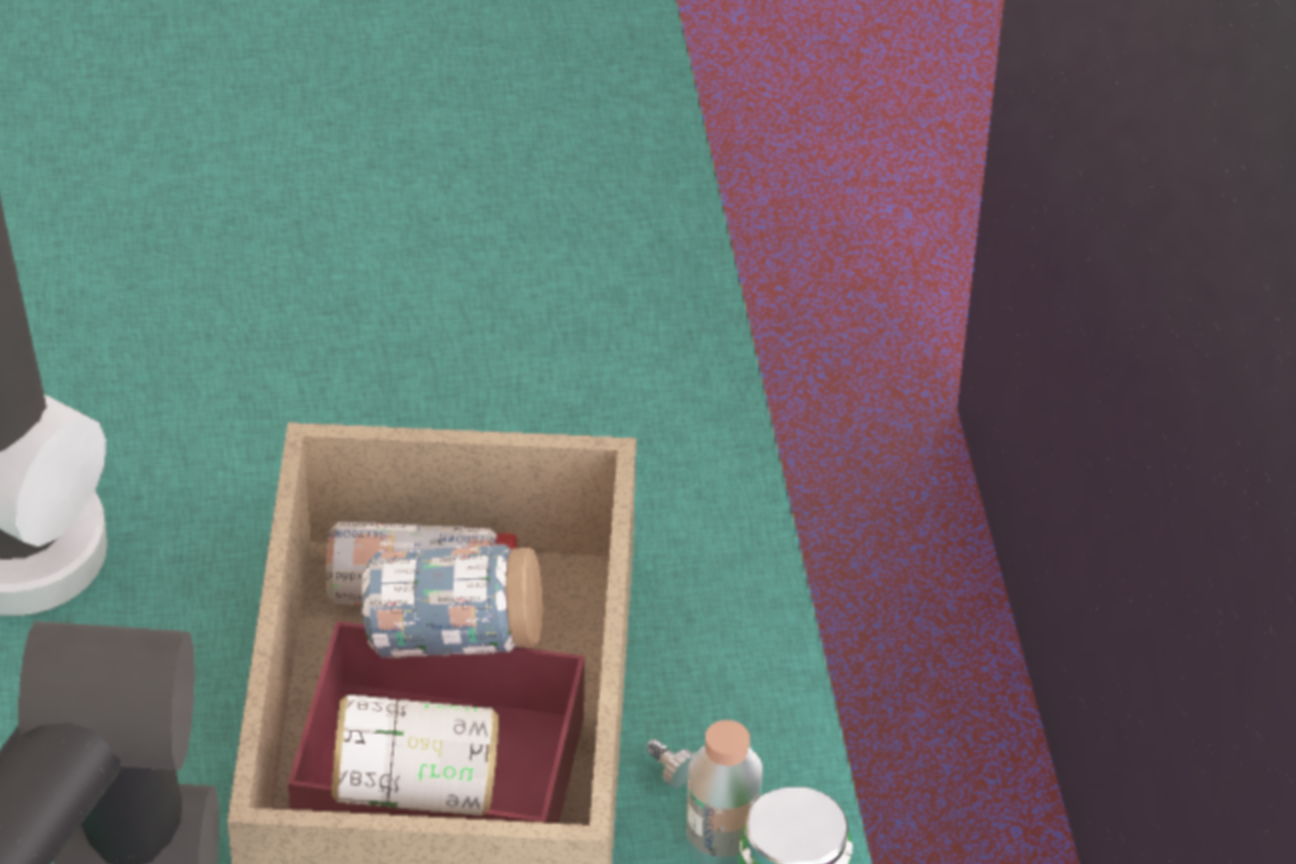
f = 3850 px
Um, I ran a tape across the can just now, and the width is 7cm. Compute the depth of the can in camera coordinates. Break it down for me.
Actual span ≈ 7.0 cm (your figure)
Edge pixels: (410, 806), (420, 703)
Apparent span = √((420 - 410)² + (806 - 703)²) = 103 px
Depth = focal length × actual span / apparent span = 3850 × 7.0 / 103 = 261.7 cm
